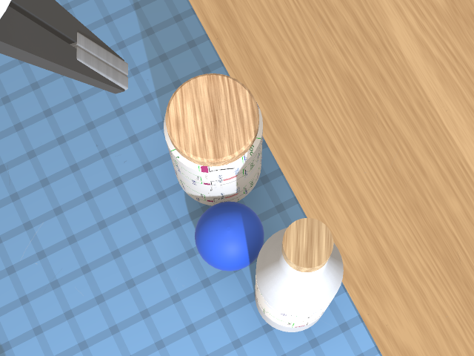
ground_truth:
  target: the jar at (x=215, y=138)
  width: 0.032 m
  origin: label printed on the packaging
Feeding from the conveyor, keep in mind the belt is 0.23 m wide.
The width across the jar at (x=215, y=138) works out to 0.032 m.
